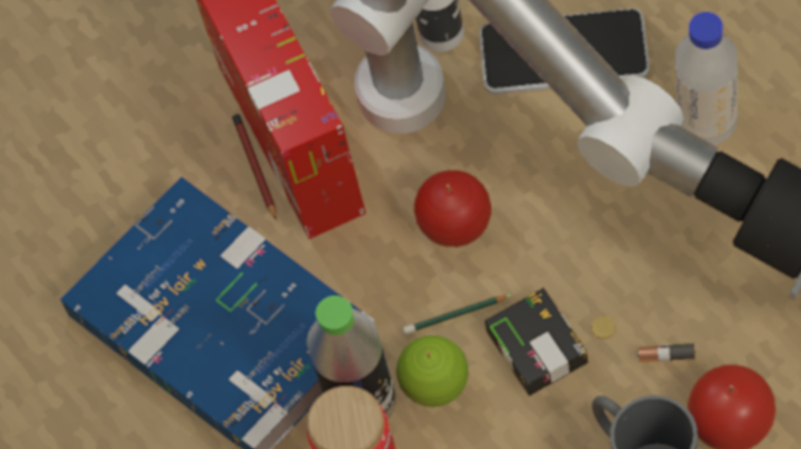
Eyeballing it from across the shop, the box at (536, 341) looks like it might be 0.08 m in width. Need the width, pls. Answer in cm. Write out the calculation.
Depth ≈ 237.5 cm
Opposite edges: (507, 361), (566, 321)
Size in the image = sqrt((566 - 507)^2 + (361 - 321)^2) = 71 px
Focal length ≈ 2700 px
Real size = depth * size in the image / focal length = 237.5 * 71 / 2700 = 6.2 cm
